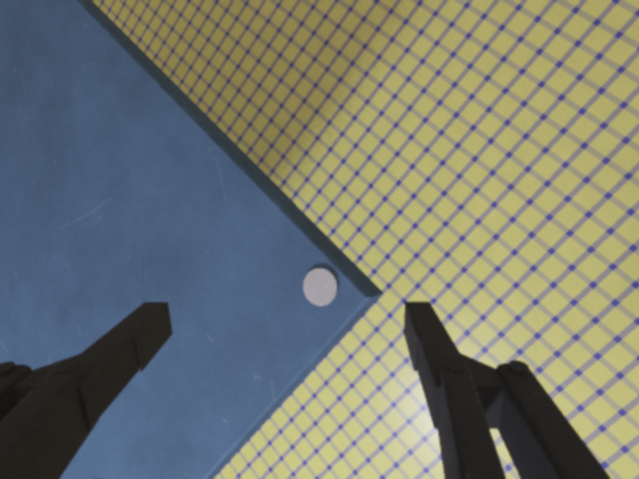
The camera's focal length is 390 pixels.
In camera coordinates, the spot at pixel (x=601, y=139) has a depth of 82.5 centimetres.
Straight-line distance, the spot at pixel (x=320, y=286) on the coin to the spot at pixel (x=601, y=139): 88.8 centimetres.
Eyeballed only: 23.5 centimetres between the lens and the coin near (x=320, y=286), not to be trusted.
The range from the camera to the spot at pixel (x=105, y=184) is 33.8 centimetres.
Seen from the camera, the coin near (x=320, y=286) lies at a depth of 24.5 centimetres.
